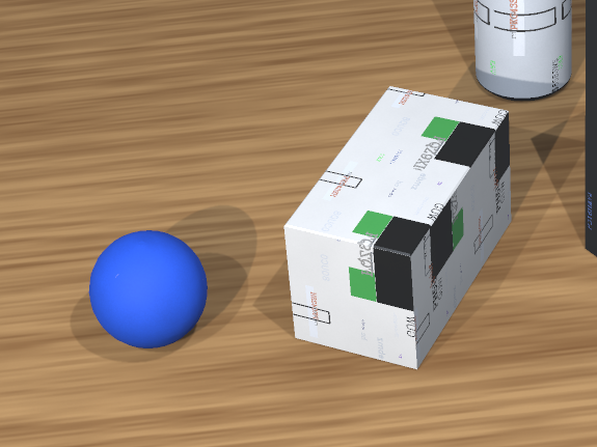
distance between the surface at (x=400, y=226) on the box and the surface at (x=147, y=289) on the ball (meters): 0.12
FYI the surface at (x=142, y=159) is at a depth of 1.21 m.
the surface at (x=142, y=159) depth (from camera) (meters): 1.21
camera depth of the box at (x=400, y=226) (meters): 1.03
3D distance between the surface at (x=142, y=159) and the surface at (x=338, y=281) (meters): 0.2
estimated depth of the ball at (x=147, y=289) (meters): 1.05
